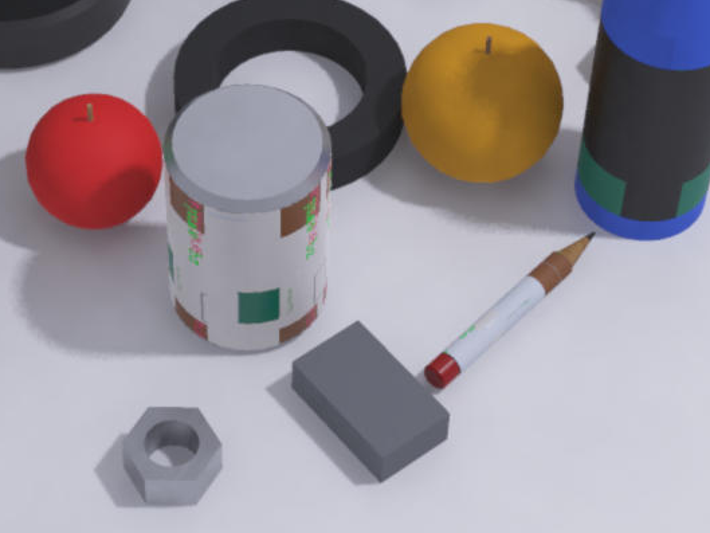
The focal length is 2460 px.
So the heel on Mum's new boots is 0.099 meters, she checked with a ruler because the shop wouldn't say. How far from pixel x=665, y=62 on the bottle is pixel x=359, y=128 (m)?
0.174
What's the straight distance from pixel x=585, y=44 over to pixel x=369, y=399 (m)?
0.263
